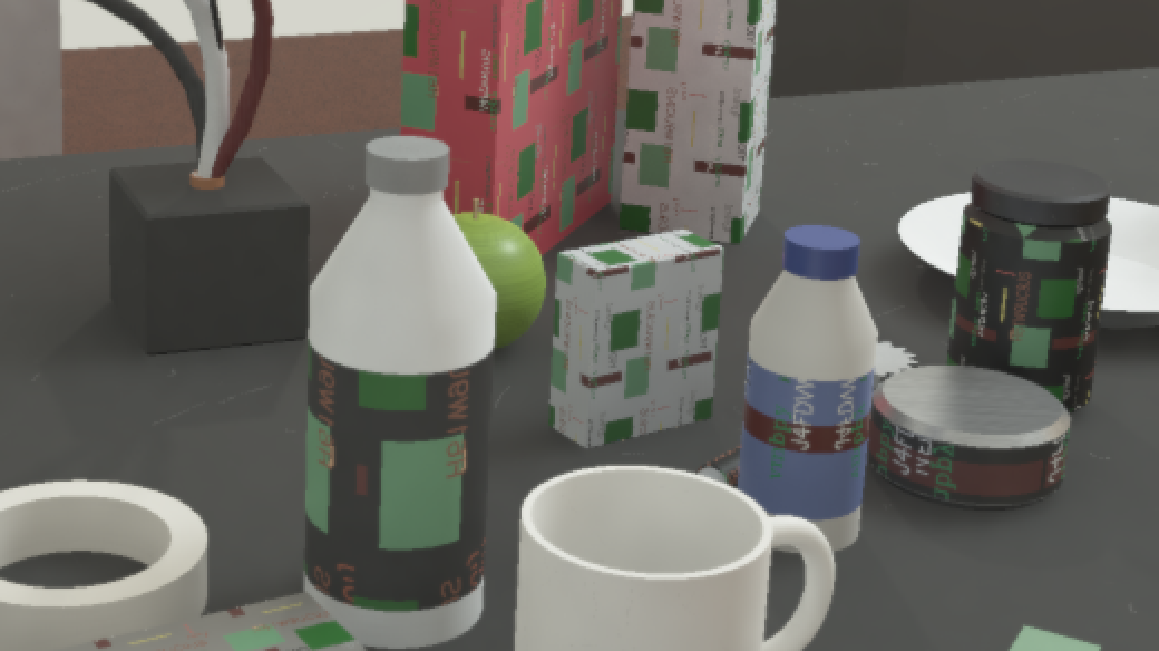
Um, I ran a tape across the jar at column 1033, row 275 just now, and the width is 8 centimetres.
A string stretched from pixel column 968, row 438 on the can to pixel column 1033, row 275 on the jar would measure 14 centimetres.
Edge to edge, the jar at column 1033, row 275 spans 8 centimetres.
